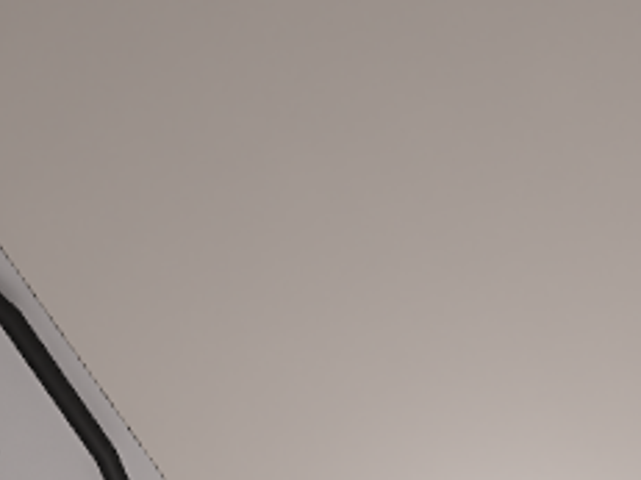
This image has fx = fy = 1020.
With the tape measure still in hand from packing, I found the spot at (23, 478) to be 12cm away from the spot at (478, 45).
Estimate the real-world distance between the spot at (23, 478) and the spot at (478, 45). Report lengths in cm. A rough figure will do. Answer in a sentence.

I get 12cm.

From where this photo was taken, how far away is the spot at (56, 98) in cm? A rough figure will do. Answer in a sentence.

The camera is 18cm from the spot at (56, 98).

